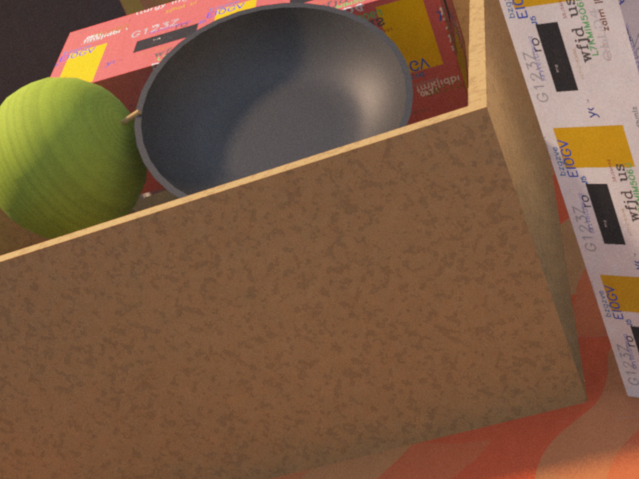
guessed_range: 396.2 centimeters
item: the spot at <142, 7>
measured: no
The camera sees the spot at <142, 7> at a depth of 471.9 centimeters.
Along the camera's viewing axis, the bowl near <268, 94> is 53 centimeters out.
